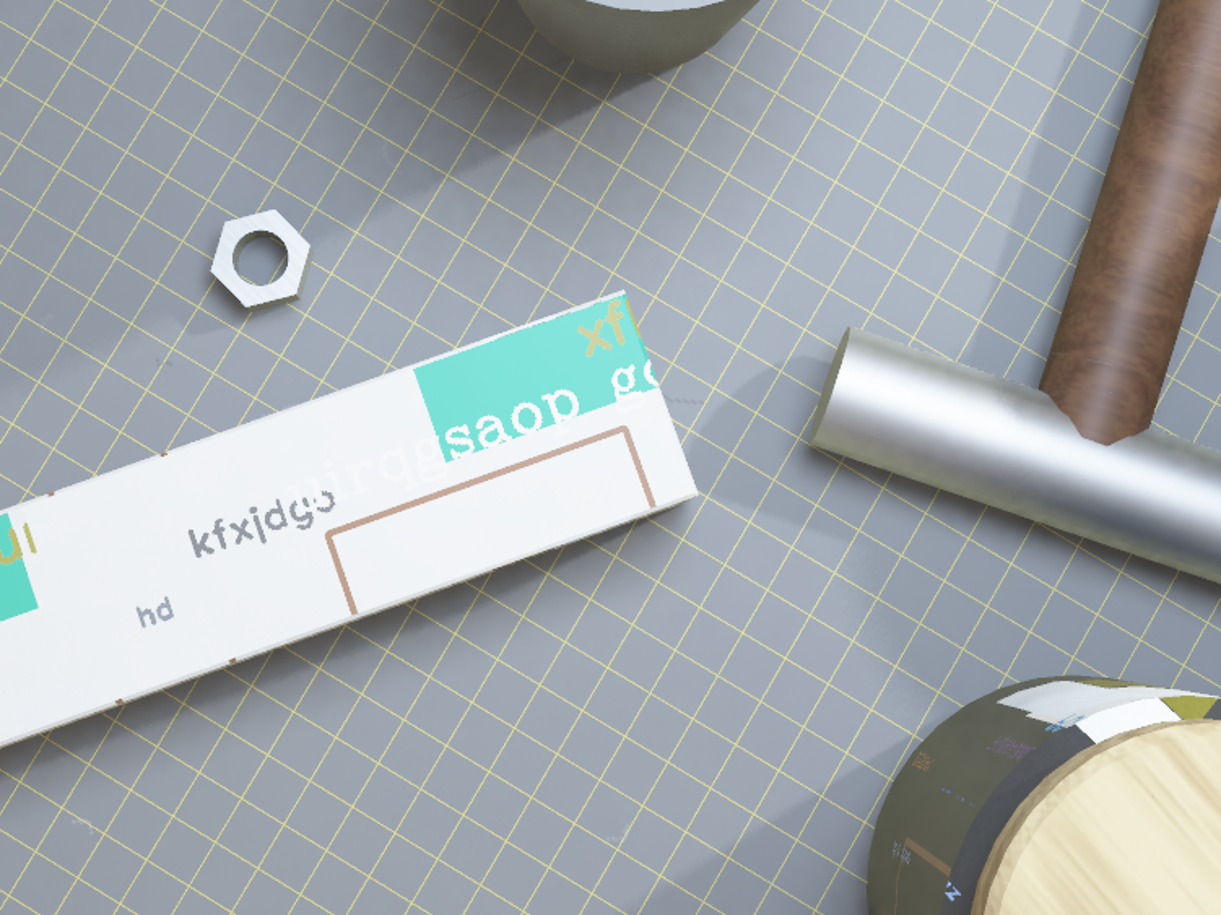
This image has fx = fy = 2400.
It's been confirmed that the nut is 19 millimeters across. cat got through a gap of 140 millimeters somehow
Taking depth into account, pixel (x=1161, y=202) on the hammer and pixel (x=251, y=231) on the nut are 160 millimeters apart.
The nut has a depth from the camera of 428 millimeters.
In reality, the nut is 19 millimeters wide.
